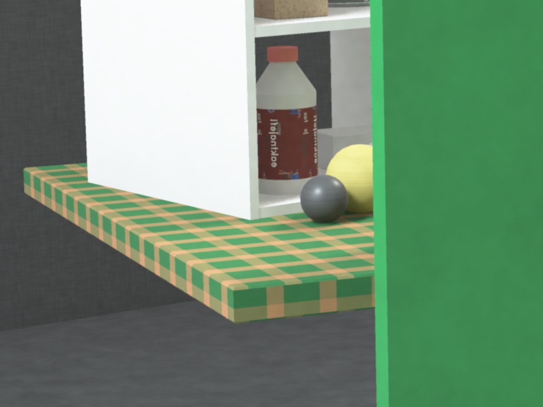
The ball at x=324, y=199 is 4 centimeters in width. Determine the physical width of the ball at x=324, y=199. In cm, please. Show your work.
Physical size = 4.0 cm (from the question)
No estimate is needed, so the answer is 4.0 cm.
